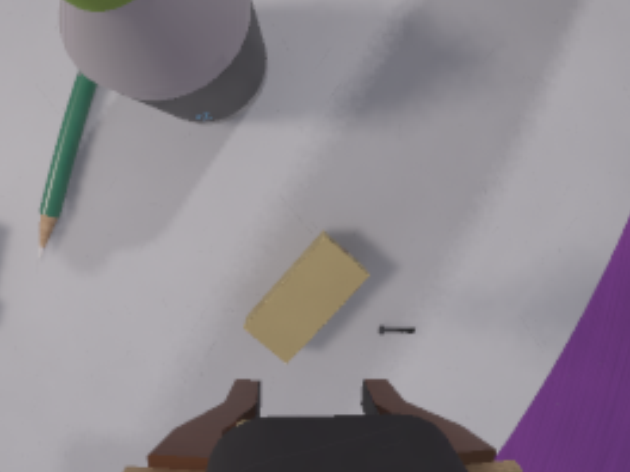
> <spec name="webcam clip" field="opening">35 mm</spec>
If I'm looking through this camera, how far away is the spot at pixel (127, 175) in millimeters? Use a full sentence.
In camera coordinates, the spot at pixel (127, 175) has a depth of 254 mm.
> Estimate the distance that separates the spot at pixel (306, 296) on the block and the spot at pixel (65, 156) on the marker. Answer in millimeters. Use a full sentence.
The direct distance between the spot at pixel (306, 296) on the block and the spot at pixel (65, 156) on the marker works out to 146 mm.
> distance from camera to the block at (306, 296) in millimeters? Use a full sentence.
The scene depth at the block at (306, 296) is 241 mm.
